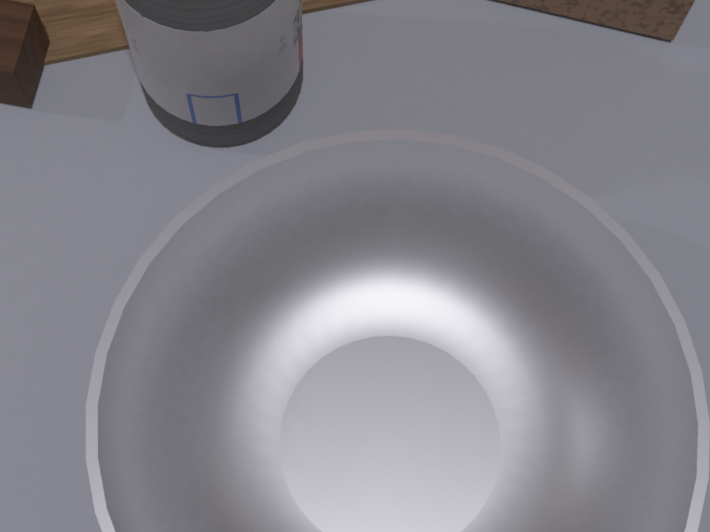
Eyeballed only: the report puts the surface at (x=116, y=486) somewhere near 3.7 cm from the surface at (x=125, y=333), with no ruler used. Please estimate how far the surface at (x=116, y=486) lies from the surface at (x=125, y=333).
Approximately 3.9 cm.
